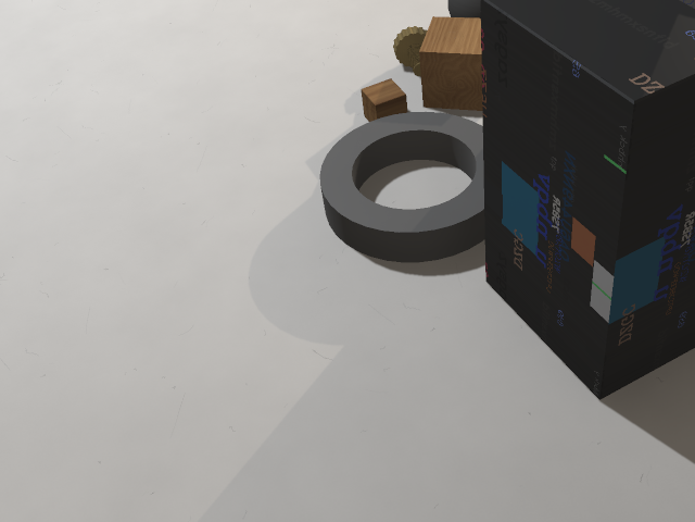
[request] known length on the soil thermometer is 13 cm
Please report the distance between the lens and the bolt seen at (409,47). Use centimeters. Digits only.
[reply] 67.7
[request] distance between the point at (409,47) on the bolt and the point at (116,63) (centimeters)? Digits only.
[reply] 23.9
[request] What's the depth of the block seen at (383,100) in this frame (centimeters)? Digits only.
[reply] 62.6
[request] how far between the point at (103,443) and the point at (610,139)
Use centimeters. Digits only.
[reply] 29.1
